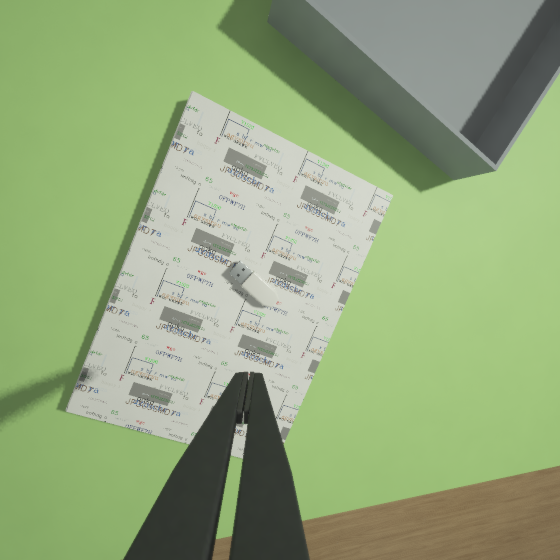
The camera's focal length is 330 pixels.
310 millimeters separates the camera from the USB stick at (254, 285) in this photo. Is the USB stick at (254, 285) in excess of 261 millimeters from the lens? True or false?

True.

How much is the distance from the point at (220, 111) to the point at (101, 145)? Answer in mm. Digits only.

113

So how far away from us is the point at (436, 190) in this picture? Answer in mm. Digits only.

365

